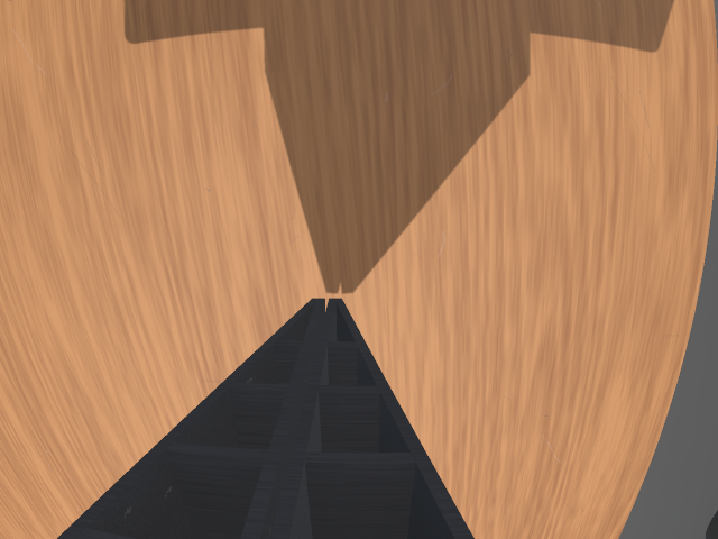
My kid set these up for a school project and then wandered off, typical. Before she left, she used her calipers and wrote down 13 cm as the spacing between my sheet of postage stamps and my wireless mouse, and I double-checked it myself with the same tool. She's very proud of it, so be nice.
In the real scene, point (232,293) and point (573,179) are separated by 11 cm, point to point.
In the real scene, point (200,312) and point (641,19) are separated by 16.6 cm, point to point.
